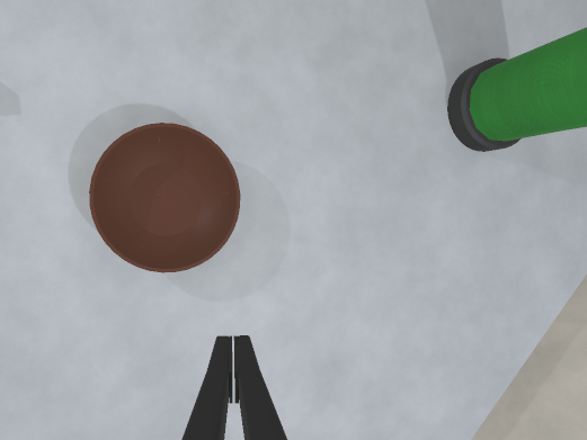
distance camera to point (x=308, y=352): 37.2 centimetres
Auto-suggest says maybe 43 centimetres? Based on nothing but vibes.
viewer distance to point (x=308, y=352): 37.2 centimetres
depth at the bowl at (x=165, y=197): 31.2 centimetres
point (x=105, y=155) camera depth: 26.7 centimetres
